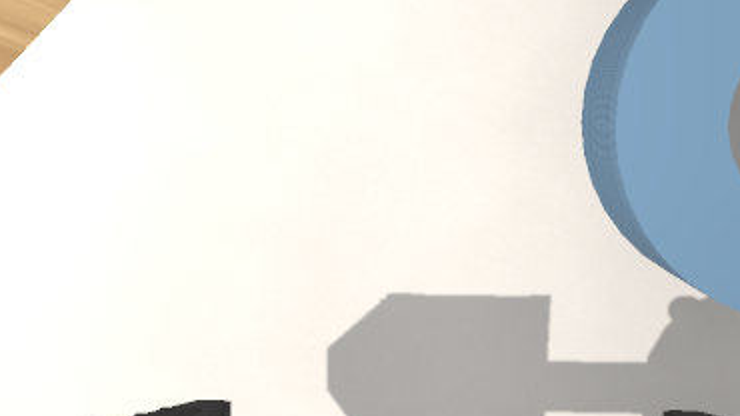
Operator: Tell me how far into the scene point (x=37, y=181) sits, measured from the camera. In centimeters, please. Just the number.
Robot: 13.7
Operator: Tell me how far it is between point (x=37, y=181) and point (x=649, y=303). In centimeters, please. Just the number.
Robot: 12.2
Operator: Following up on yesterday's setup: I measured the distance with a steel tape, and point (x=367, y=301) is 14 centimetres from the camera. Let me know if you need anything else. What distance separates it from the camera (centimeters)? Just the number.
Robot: 14
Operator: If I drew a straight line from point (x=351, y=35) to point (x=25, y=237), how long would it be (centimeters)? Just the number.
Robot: 7.5
